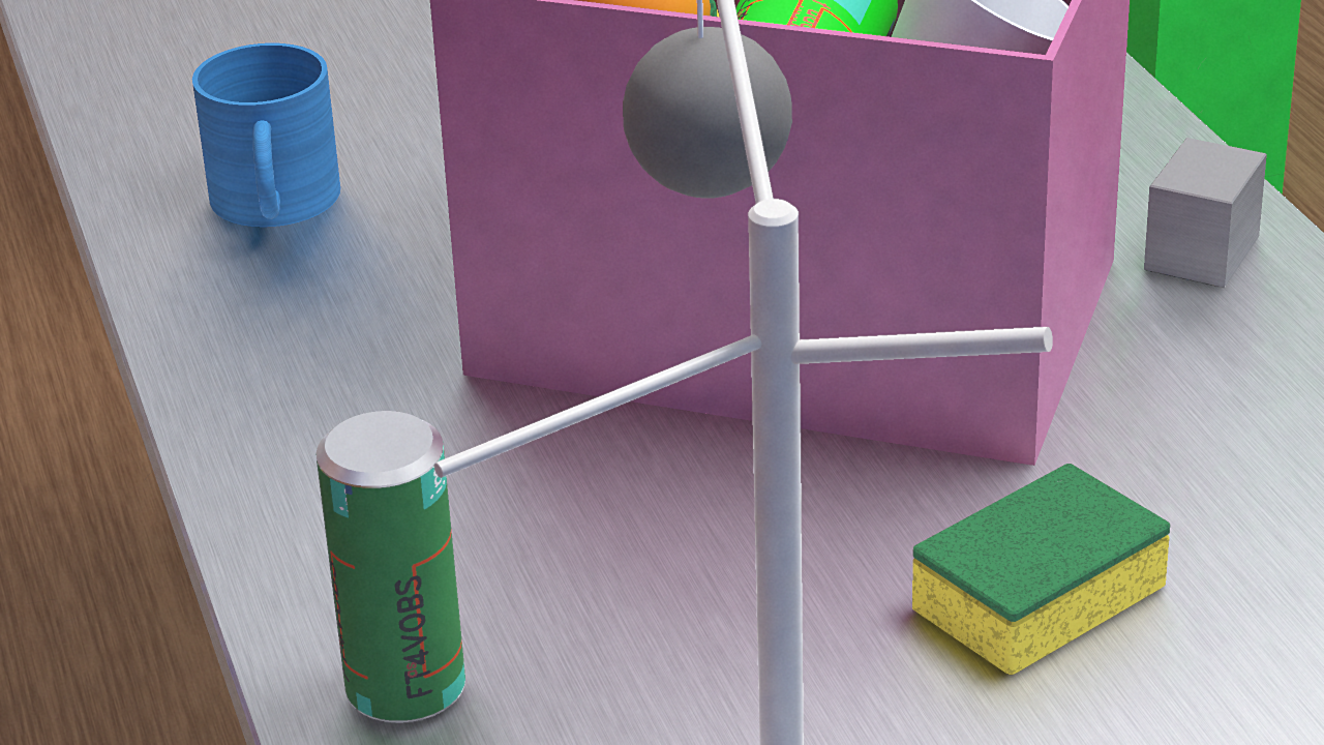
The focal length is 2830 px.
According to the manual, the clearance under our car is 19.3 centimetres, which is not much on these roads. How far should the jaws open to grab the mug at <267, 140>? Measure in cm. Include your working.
Depth ≈ 158.4 cm
Endpoints: (201, 143), (333, 126)
Apparent span = √((333 − 201)² + (143 − 126)²) = 133 px
True span = depth × apparent span ÷ focal length = 158.4 × 133 ÷ 2830 = 7.4 cm
